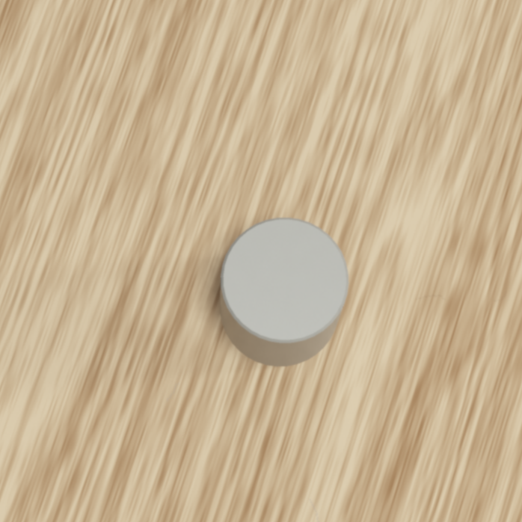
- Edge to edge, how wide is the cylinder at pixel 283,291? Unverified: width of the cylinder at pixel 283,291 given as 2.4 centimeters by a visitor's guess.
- 3.1 centimeters
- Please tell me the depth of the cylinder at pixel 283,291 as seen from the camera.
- 50.1 centimeters
